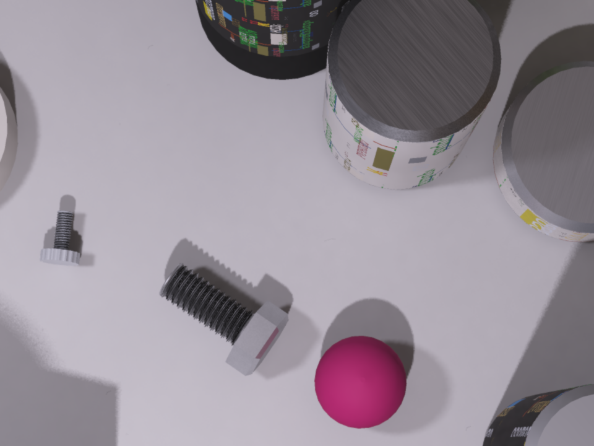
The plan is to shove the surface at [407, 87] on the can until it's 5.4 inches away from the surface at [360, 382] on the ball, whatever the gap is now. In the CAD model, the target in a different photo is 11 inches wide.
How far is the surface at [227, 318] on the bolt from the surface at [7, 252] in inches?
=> 4.7 inches
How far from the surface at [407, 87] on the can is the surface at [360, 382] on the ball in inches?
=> 5.5 inches
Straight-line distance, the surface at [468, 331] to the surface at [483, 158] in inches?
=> 3.4 inches
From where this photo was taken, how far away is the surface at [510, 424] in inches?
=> 21.8 inches
